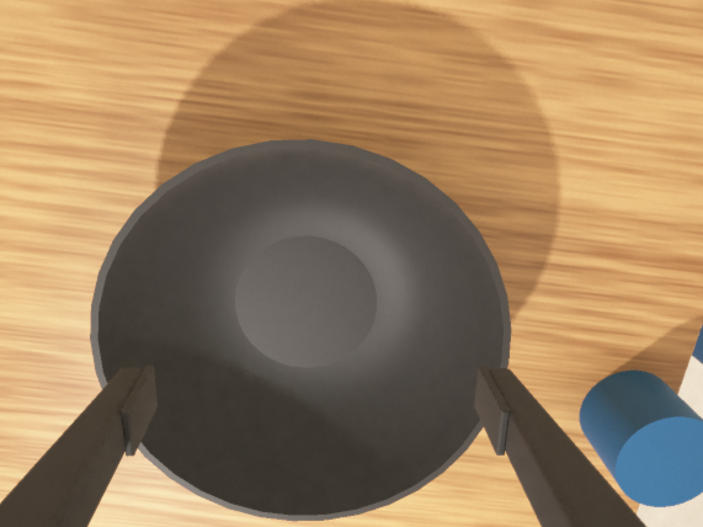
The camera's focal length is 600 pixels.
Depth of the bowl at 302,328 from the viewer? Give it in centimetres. 28.1 cm
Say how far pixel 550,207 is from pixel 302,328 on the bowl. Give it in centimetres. 12.5 cm
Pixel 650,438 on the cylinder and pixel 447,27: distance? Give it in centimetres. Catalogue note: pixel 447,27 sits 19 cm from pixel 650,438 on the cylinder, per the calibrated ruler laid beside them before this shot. 19 cm
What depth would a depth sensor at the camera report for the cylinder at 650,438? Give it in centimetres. 25.8 cm
